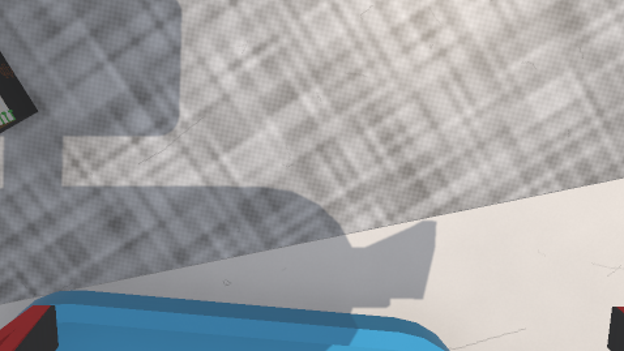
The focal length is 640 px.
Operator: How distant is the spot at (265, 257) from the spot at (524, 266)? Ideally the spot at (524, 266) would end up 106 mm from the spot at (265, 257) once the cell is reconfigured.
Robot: 88 mm
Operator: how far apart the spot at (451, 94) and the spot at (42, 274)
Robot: 150 mm
